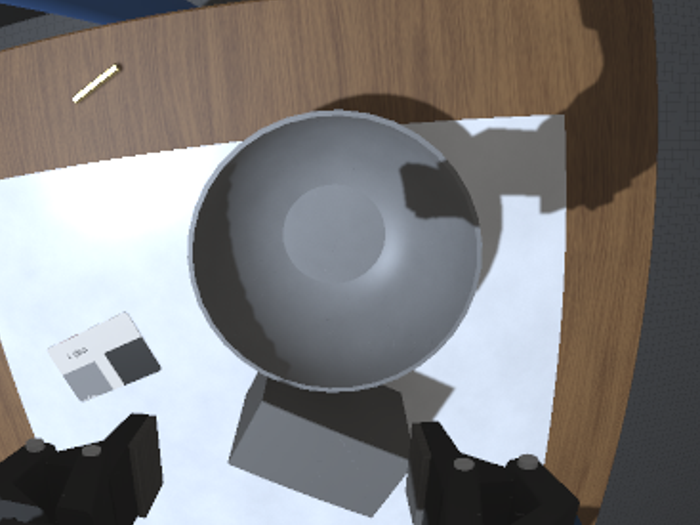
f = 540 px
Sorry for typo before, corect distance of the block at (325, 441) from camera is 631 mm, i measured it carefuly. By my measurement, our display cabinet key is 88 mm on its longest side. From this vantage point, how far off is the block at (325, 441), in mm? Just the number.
631
